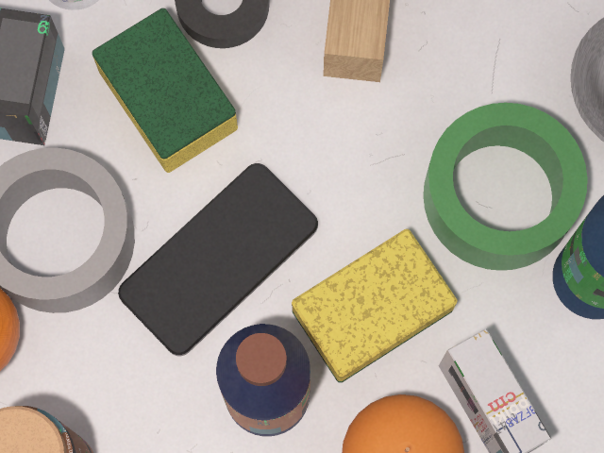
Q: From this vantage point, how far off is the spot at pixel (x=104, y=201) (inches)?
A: About 40.3 inches
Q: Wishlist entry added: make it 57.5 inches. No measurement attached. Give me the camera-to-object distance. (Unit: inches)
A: About 40.3 inches
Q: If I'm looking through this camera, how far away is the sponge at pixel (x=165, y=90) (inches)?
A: About 41.4 inches
